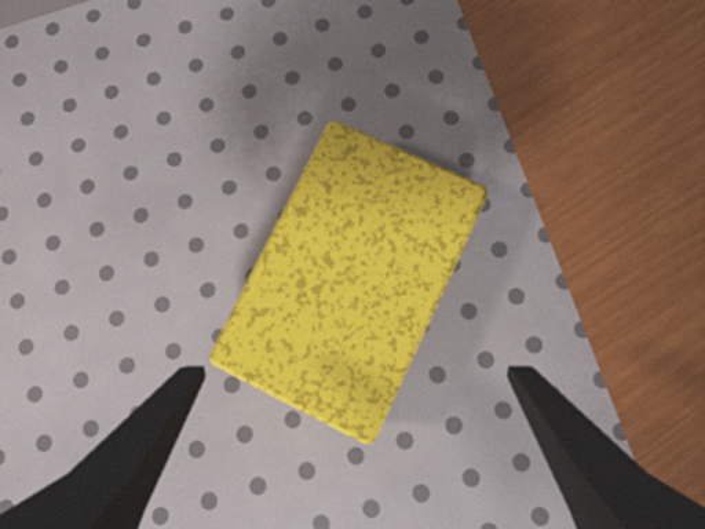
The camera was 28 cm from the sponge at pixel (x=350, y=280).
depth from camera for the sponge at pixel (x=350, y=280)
28 cm.
